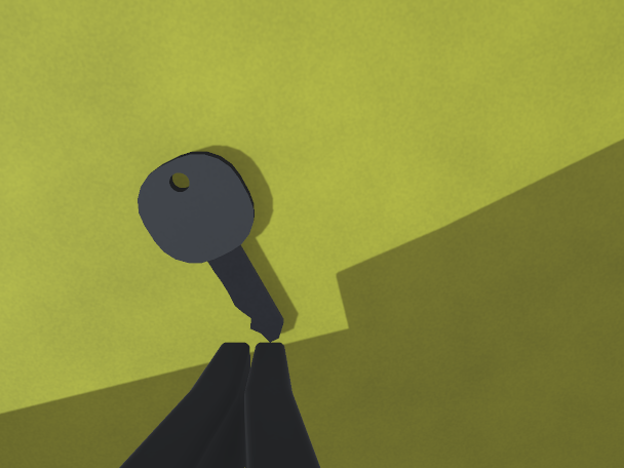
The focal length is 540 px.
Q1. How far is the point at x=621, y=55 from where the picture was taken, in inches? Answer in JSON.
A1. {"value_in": 4.2}

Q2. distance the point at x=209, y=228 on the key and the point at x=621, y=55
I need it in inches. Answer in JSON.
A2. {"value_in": 3.6}

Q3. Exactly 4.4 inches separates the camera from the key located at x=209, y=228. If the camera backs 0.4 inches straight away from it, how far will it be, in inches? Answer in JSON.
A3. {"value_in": 4.8}

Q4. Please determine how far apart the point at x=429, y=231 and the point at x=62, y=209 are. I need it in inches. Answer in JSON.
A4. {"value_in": 3.1}

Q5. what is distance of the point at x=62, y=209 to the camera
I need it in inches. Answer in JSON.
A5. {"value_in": 4.4}

